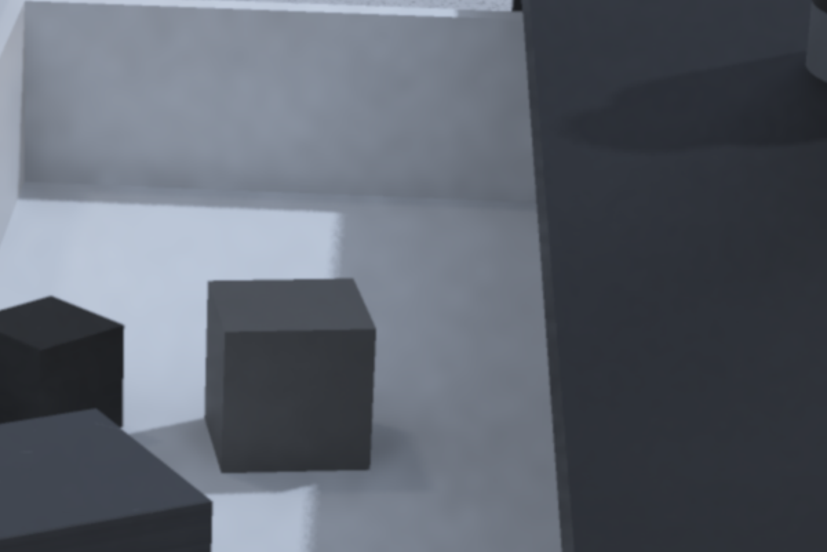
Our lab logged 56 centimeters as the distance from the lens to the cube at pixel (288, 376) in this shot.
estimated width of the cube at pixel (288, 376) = 2.8 centimeters.
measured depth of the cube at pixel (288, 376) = 56 centimeters.
